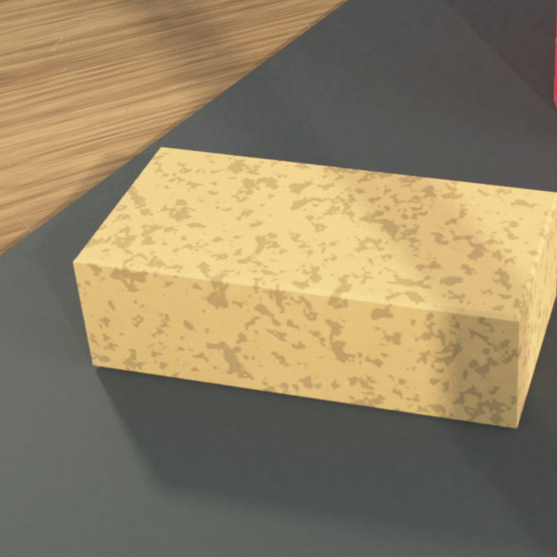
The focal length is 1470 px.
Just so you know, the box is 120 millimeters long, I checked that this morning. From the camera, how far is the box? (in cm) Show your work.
Physical size ≈ 12.0 cm (your figure)
Edge pixels: (87, 243), (549, 312)
Apparent size = sqrt((549 - 87)^2 + (312 - 243)^2) = 467 px
Depth = focal length * physical size / apparent size = 1470 * 12.0 / 467 = 37.8 cm
